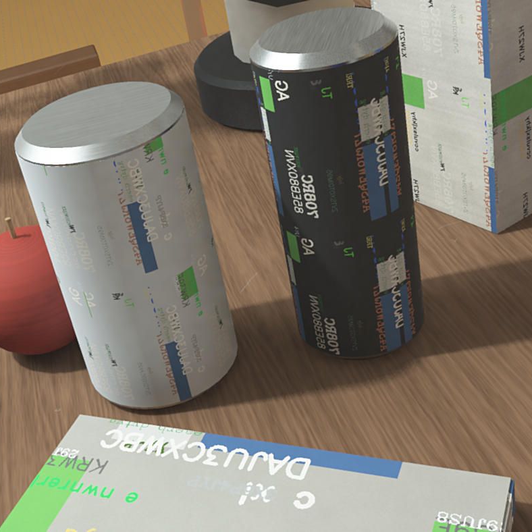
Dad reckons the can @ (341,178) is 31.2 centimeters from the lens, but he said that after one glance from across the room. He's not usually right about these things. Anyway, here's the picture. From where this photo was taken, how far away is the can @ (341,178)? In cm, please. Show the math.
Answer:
Real span ≈ 13.8 cm
Edges: (320, 10), (353, 360)
Apparent span = sqrt((353 - 320)^2 + (360 - 10)^2) = 352 px
Focal length ≈ 930 px
Depth = focal length * real span / apparent span = 930 * 13.8 / 352 = 36.5 cm
